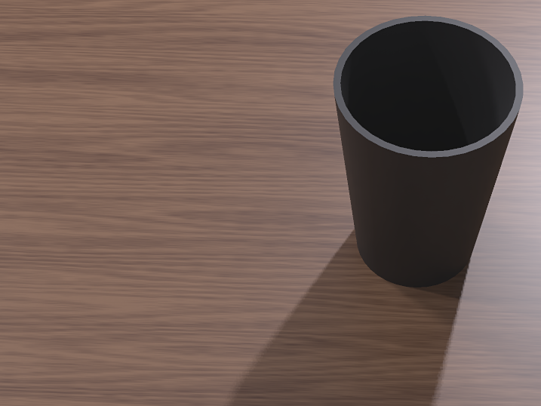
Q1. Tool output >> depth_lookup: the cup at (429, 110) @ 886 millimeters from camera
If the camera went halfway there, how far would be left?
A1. 443 millimeters

